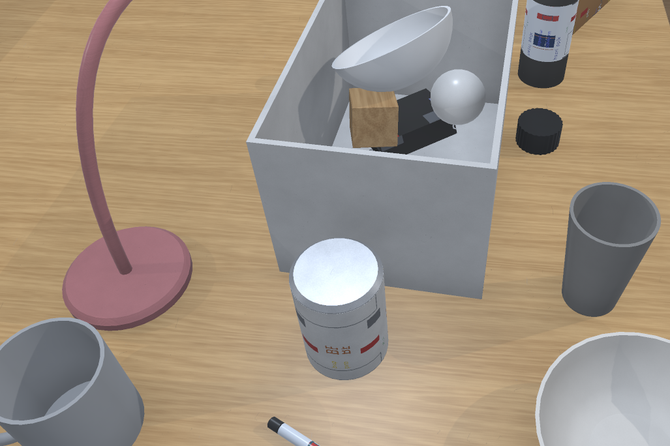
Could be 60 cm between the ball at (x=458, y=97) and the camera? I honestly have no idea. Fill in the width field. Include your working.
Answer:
Distance from the camera ≈ 66.1 cm
Endpoints: (430, 97), (485, 97)
Size in the image = 485 - 430 = 55 px
Focal length ≈ 660 px
Physical size = distance from the camera * size in the image / focal length = 66.1 * 55 / 660 = 5.5 cm
